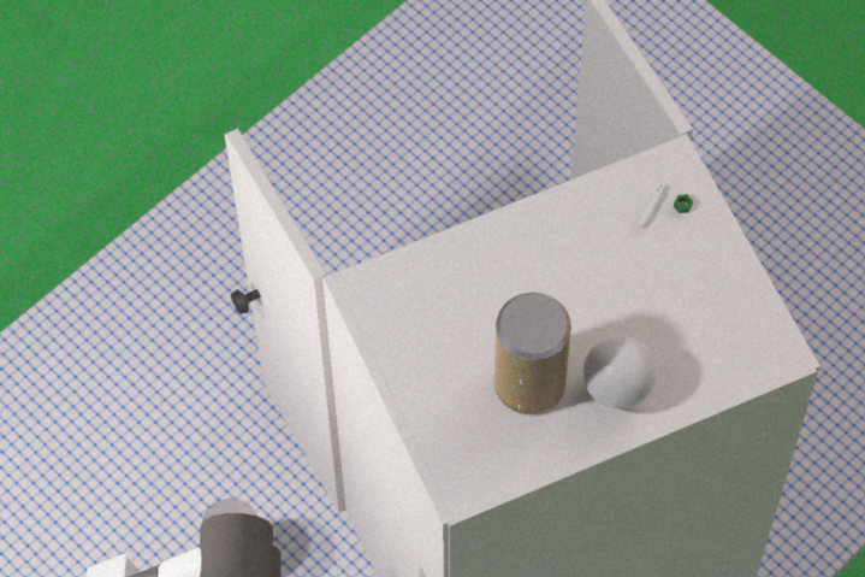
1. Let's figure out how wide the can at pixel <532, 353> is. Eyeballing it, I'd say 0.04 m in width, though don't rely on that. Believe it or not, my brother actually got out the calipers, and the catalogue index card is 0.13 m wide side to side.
0.06 m.
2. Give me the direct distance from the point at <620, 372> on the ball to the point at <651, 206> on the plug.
0.21 m.
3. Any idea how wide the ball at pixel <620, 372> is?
0.06 m.
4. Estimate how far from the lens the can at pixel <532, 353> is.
2.16 m.
